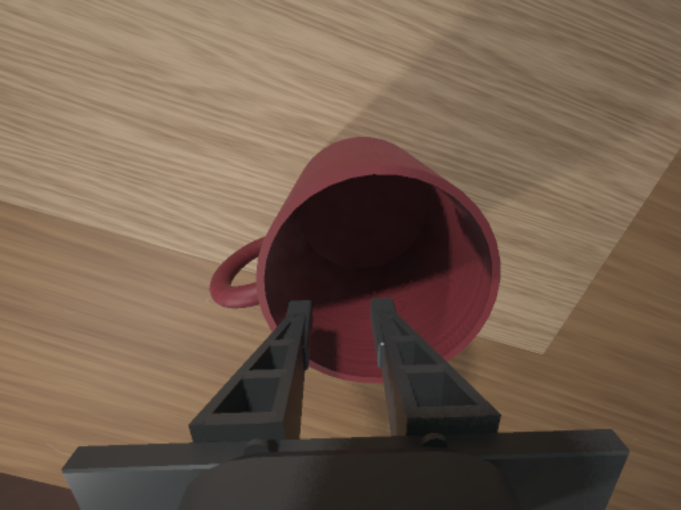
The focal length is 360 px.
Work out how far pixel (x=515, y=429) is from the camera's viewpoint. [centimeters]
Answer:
About 31.5 cm.
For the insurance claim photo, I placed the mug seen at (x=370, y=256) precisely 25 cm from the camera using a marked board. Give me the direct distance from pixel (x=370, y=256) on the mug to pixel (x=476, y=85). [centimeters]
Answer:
12.4 cm
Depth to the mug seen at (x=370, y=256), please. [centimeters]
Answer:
The answer is 25 cm.
